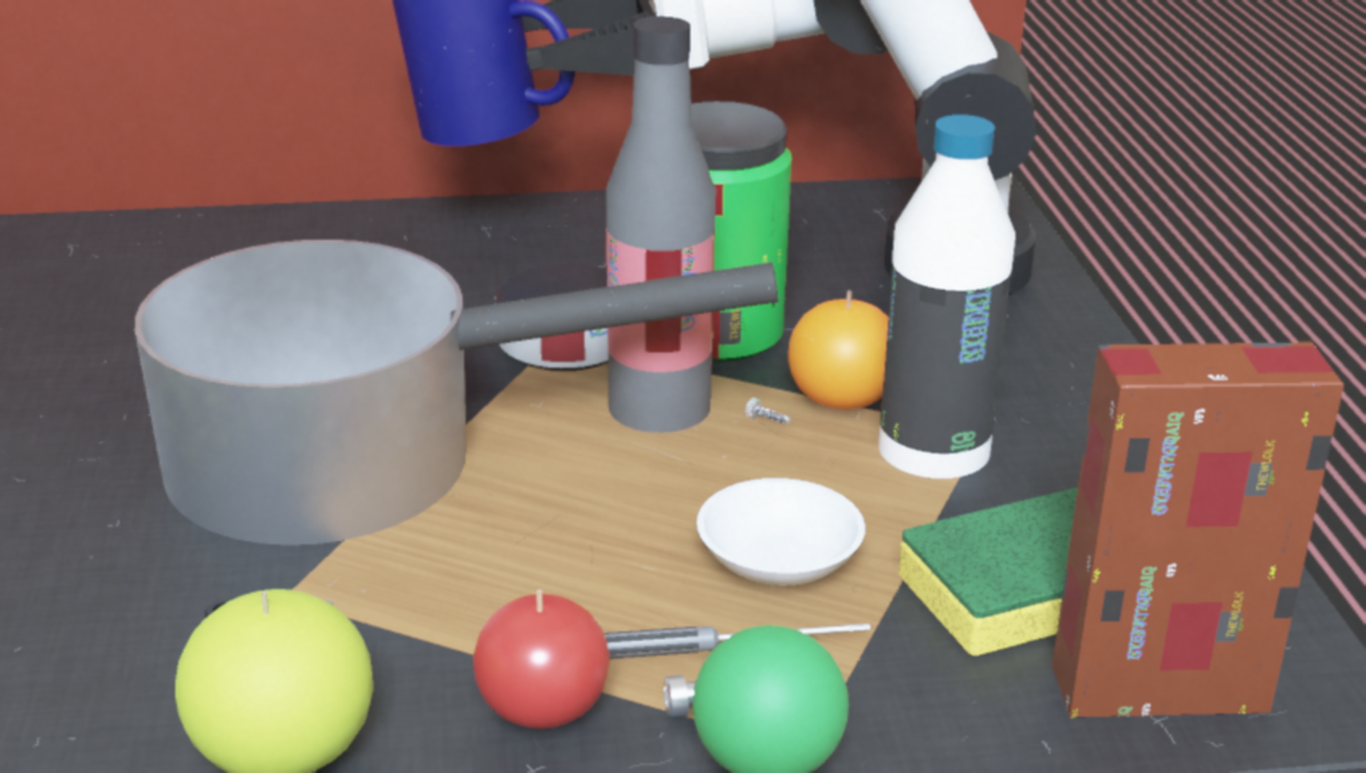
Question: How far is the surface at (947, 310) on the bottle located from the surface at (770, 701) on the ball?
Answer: 11.1 inches

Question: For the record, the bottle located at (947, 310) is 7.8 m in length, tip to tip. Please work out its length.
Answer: Roughly 7.8 inches. The 7.8 m figure must have the wrong number or unit.

